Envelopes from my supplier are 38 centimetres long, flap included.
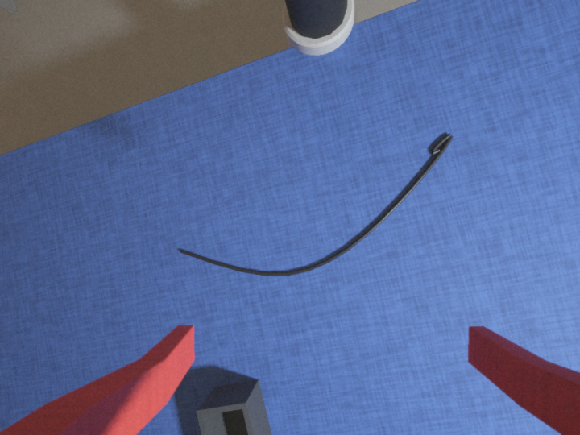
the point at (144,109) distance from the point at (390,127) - 35 centimetres
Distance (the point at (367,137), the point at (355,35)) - 13 centimetres
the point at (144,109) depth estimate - 41 centimetres
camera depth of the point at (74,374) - 43 centimetres
